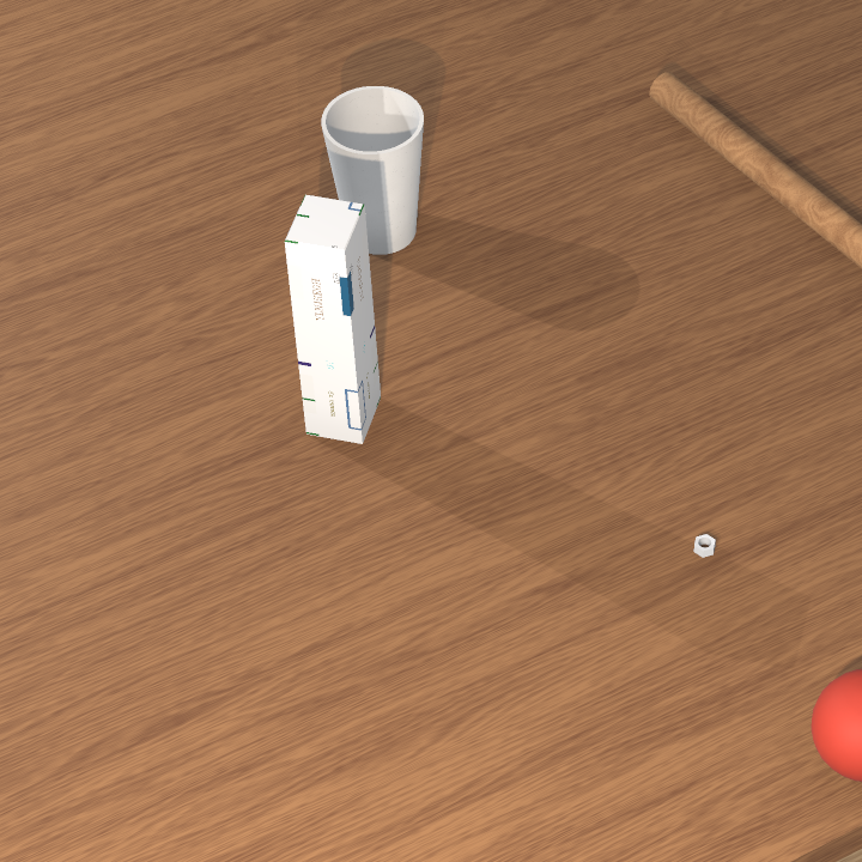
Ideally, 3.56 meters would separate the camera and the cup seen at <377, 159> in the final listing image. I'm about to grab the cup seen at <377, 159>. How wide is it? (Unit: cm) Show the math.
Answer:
Depth ~ 205.6 cm
Endpoints: (332, 170), (419, 170)
Span in the image = 419 - 332 = 87 px
Focal length ~ 2990 px
Physical span = depth * span in the image / focal length = 205.6 * 87 / 2990 = 6.0 cm
